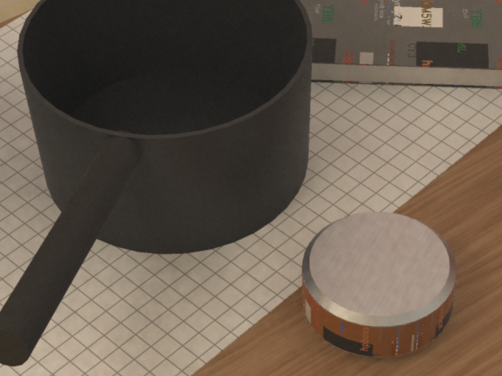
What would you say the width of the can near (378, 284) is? In reality, the can near (378, 284) is 8.3 centimetres wide.
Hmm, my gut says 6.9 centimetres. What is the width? Width-wise, the can near (378, 284) comes in at 8.3 centimetres.
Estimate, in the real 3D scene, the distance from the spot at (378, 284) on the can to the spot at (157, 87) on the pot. From the spot at (378, 284) on the can to the spot at (157, 87) on the pot it is 24.3 centimetres.
